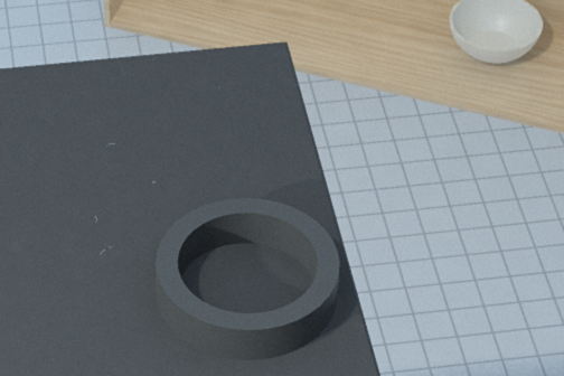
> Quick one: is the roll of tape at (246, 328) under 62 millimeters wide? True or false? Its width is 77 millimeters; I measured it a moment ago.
false
